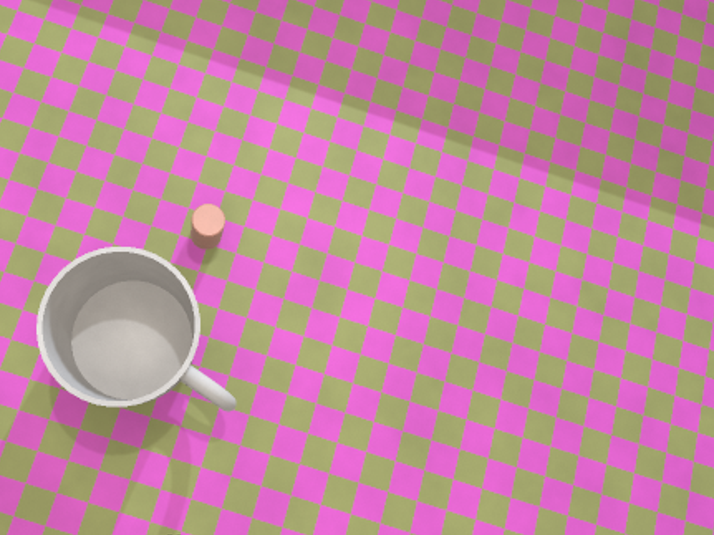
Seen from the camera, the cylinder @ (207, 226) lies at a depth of 347 mm.
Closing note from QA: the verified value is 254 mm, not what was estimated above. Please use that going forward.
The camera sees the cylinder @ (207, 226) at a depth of 254 mm.
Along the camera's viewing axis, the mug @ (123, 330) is 251 mm out.
